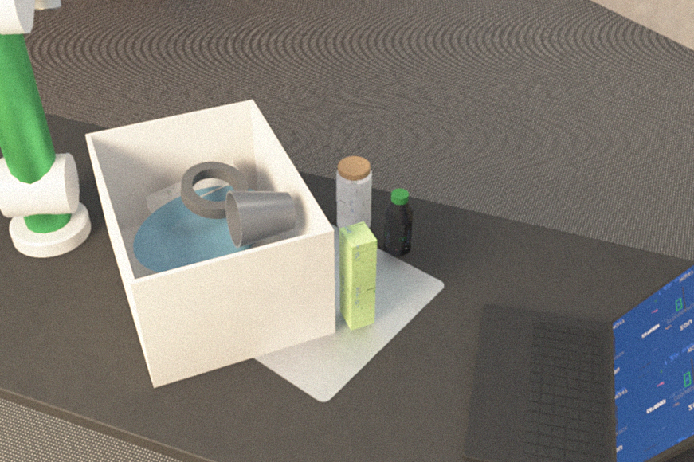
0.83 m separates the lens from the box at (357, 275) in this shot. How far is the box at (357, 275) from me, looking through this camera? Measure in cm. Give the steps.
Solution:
Distance from the camera ≈ 83.0 cm (given)
Answer: 83.0 cm
